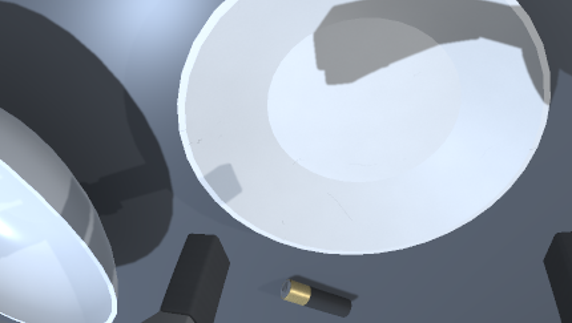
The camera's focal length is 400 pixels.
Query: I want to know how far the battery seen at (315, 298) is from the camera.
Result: 25.5cm
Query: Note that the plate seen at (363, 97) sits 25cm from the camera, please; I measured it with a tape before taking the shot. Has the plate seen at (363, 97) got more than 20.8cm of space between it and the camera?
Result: yes
